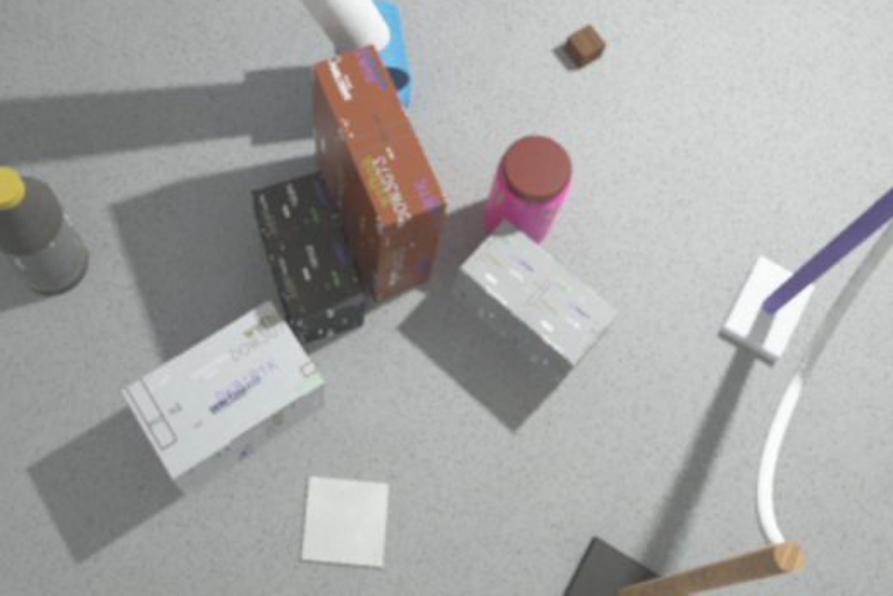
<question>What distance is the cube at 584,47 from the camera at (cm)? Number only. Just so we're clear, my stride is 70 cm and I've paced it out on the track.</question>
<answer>113.7</answer>
